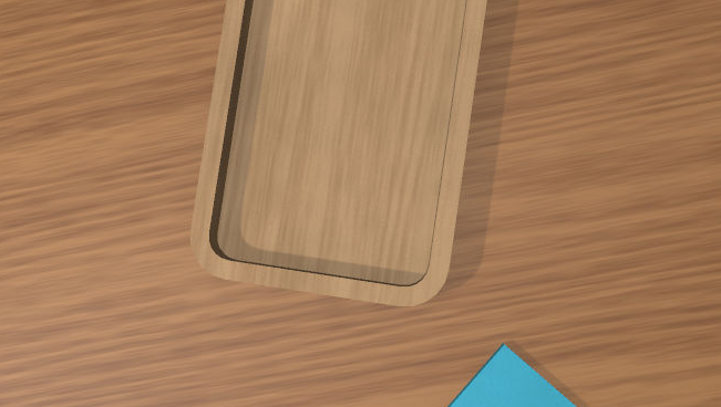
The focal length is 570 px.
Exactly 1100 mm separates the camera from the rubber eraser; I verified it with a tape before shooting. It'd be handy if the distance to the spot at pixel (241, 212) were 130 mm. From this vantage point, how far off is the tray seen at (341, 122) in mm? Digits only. 238
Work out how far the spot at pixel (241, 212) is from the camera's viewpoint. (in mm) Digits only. 239
